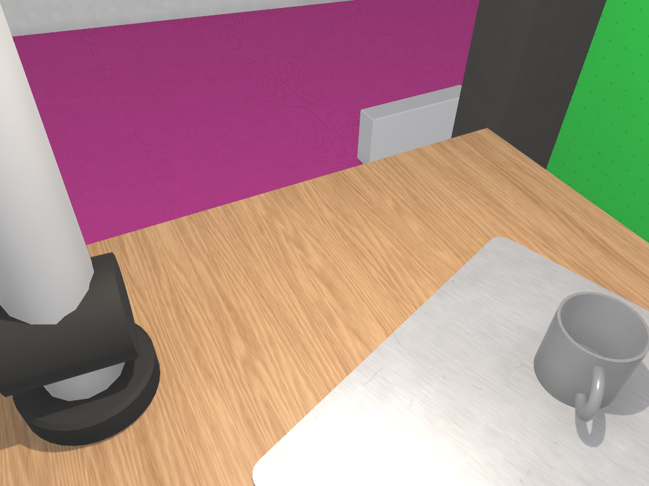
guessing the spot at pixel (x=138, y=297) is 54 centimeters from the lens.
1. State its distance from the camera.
About 62.6 centimeters from the camera.
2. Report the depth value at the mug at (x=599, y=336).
The mug at (x=599, y=336) sits about 56.2 centimeters away.
